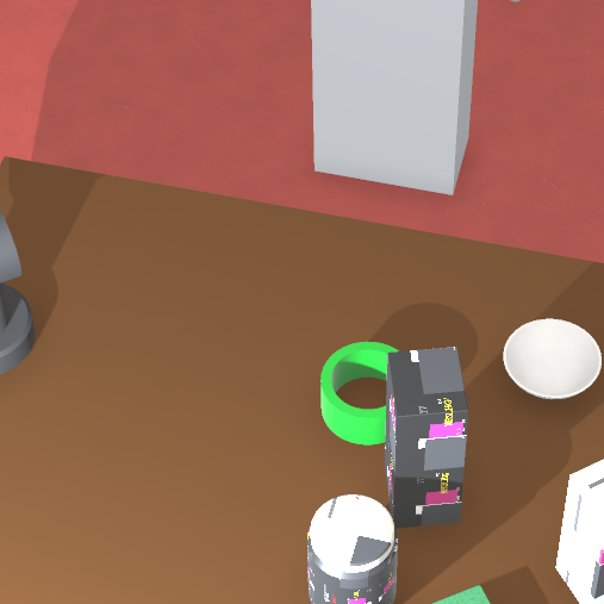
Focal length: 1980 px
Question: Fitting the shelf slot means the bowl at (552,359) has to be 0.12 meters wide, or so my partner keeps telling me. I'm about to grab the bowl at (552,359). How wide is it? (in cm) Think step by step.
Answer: Distance from the camera ≈ 210.5 cm
Edge pixels: (504, 359), (601, 359)
Size in pixels = 601 − 504 = 97 px
Physical size = distance from the camera × size in pixels ÷ focal length = 210.5 × 97 ÷ 1980 = 10.3 cm
